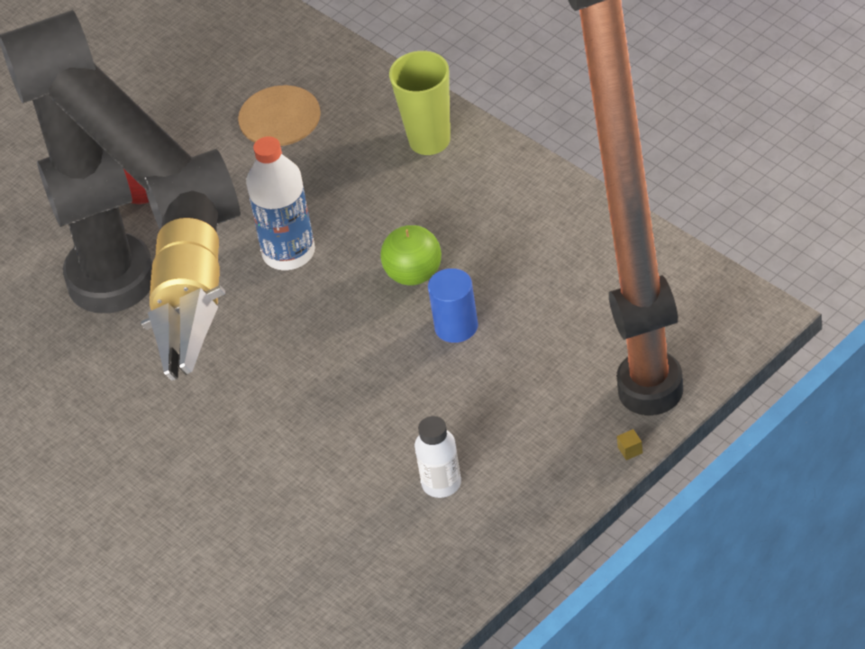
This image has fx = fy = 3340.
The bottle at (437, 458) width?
0.04 meters
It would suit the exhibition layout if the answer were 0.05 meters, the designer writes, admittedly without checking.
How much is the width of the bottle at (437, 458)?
0.04 meters
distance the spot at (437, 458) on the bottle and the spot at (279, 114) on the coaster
0.63 meters
